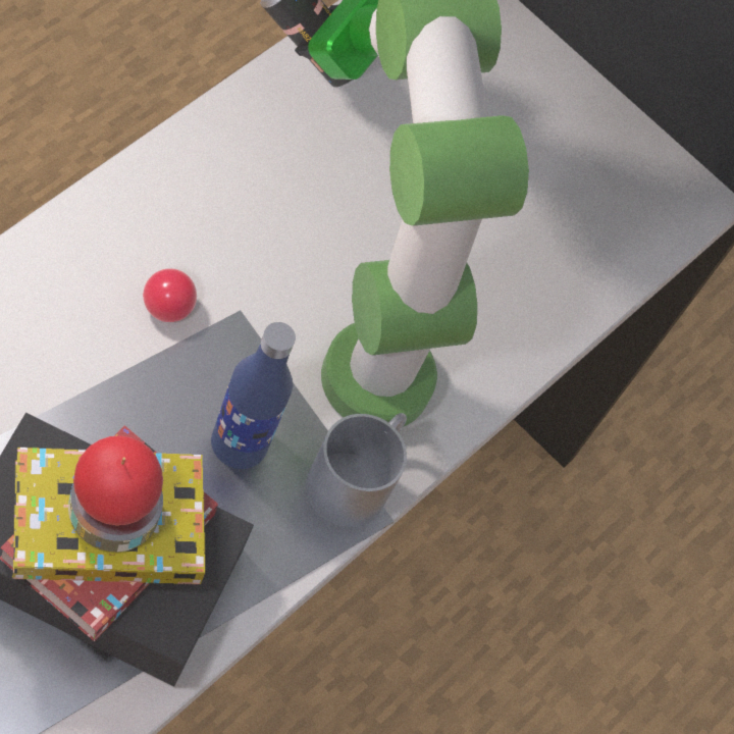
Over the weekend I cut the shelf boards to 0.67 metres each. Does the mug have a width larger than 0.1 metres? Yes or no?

no

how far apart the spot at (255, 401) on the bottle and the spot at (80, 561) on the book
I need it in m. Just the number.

0.23

